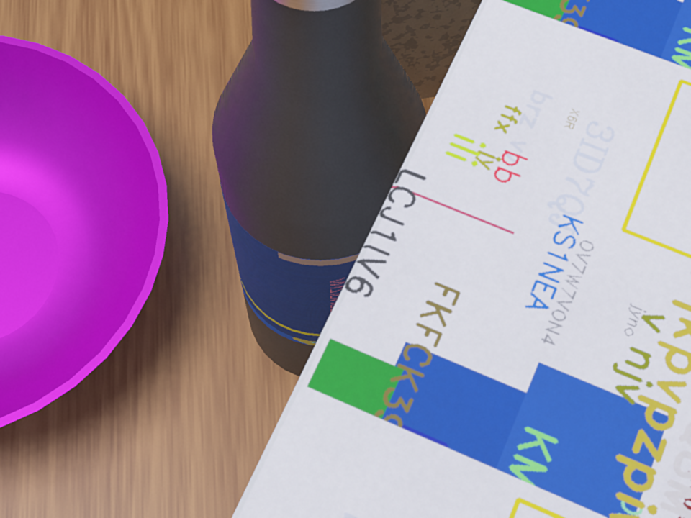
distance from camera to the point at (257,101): 28.6 centimetres.
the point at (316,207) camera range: 30.3 centimetres.
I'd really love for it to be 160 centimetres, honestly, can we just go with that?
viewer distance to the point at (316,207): 30.3 centimetres.
